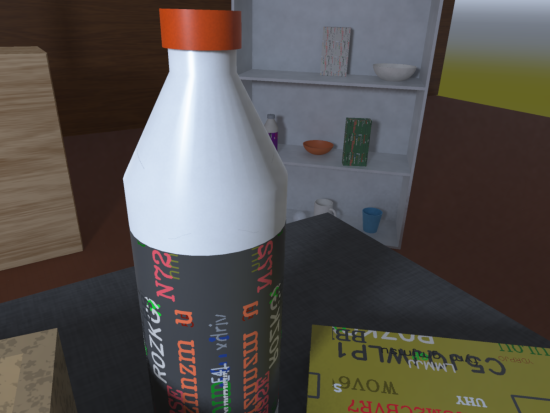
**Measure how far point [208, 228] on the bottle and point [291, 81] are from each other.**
around 138.4 centimetres

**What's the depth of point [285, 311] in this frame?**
around 32.8 centimetres

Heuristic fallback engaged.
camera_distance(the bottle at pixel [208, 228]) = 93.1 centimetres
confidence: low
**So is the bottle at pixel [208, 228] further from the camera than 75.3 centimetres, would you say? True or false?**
false

